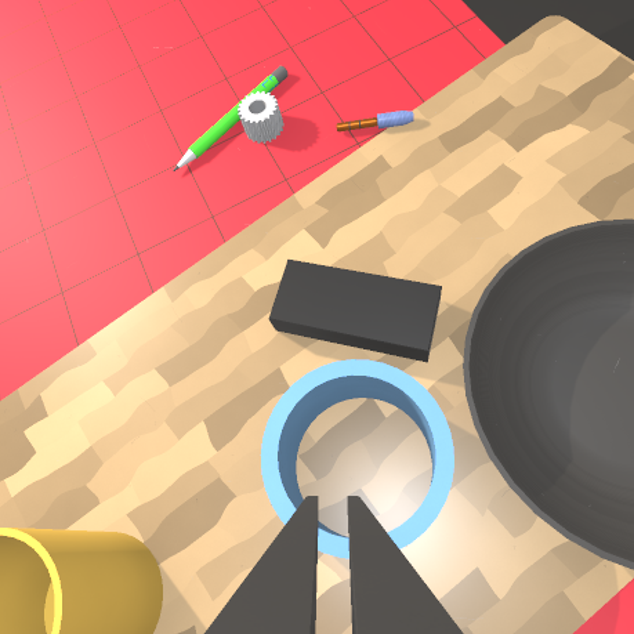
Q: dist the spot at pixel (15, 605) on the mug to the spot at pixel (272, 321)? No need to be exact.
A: 20 cm
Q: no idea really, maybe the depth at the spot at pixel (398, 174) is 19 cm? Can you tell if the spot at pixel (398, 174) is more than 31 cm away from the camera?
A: Yes
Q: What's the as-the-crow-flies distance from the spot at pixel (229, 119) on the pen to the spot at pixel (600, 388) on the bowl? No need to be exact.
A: 31 cm
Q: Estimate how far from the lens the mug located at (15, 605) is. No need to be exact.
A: 28 cm
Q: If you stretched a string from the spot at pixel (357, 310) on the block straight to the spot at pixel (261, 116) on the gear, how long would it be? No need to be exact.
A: 17 cm
